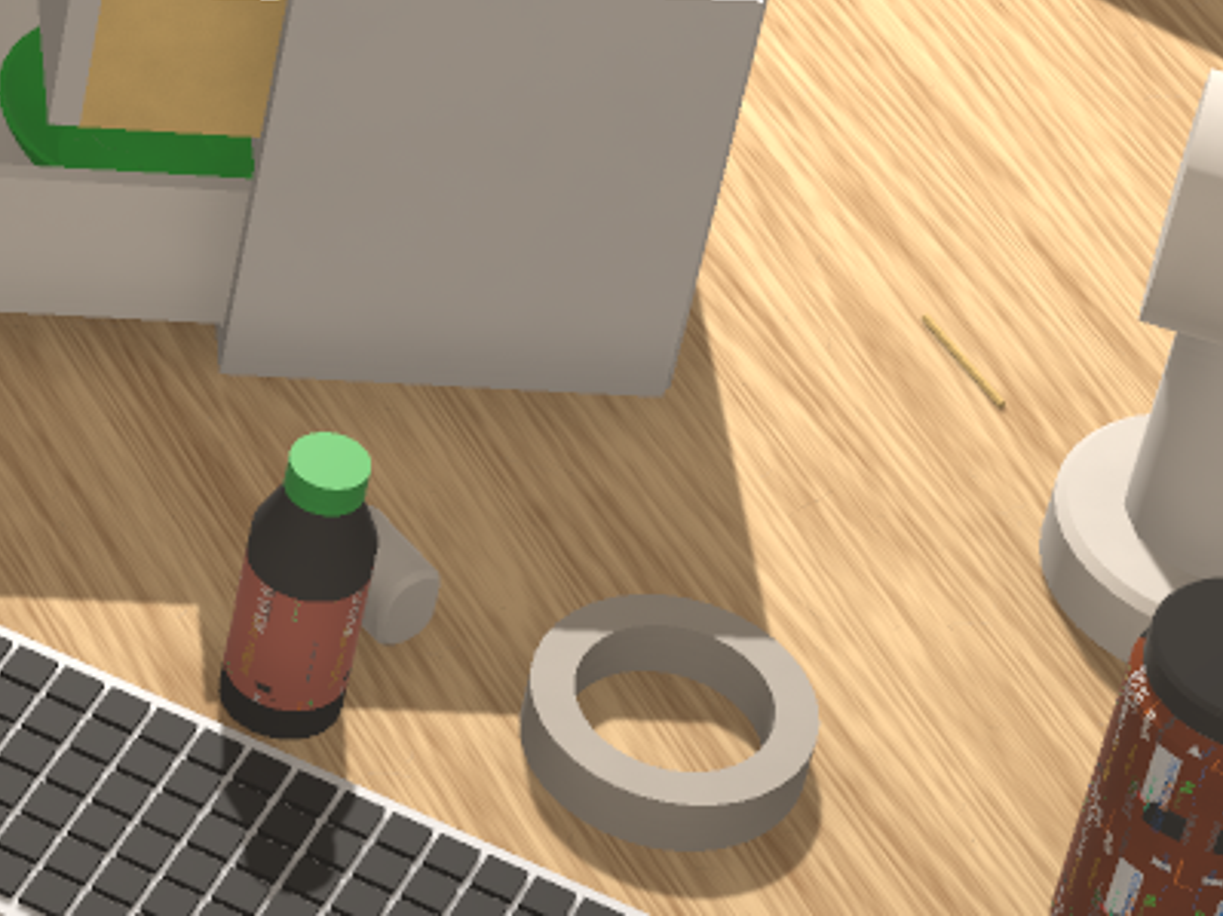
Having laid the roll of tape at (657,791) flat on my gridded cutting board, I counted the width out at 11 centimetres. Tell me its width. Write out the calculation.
Actual size ~ 11.0 cm (from the question)
No estimate is needed, so the answer is 11.0 cm.
